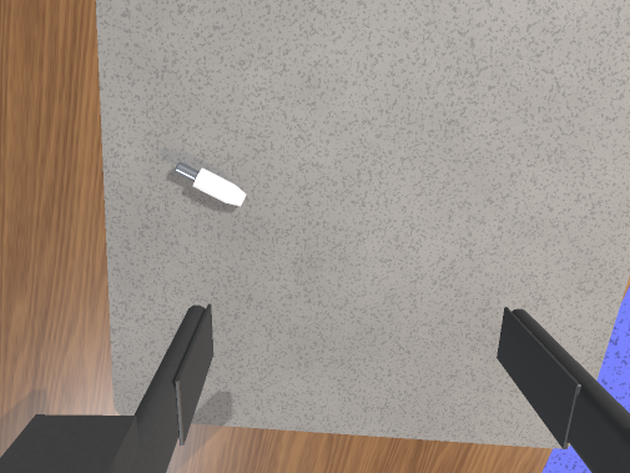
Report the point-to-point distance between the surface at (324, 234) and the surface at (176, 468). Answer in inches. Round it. 7 in
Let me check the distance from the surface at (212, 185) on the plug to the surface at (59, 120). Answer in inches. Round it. 3 in
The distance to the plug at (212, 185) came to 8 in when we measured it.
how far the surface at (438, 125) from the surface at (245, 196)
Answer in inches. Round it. 4 in
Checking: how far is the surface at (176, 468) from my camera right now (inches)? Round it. 10 in
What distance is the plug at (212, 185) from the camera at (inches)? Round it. 8 in
